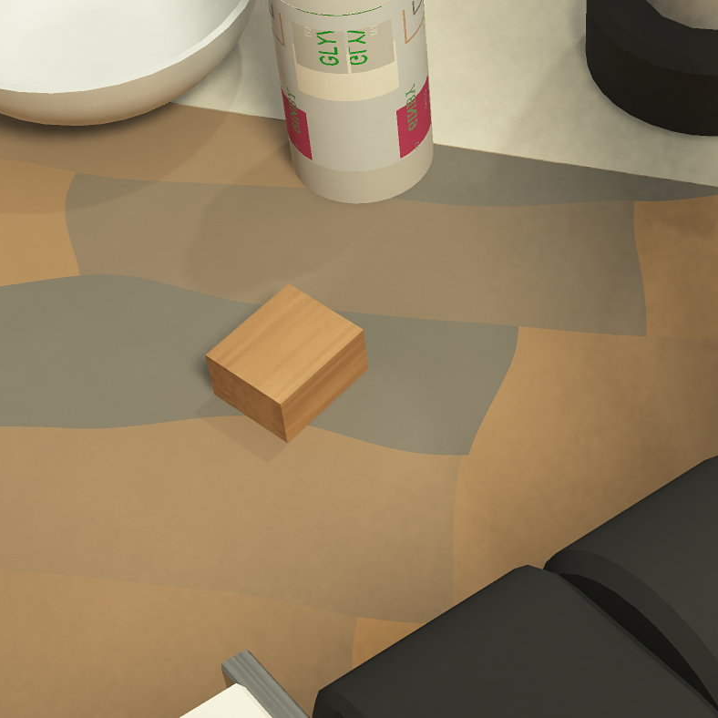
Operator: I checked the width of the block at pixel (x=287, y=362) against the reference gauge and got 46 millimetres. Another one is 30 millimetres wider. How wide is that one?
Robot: That would be 76 millimetres.
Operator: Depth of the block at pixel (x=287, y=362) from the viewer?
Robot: It's 610 millimetres away.
